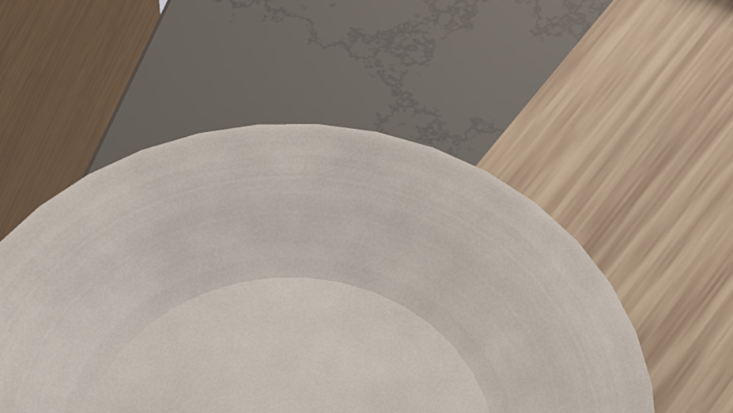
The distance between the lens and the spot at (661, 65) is 35.6 inches.
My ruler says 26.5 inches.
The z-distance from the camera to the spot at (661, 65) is 26.5 inches.
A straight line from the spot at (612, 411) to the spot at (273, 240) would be 3.7 inches long.
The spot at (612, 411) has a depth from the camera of 23.5 inches.
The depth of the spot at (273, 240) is 24.9 inches.
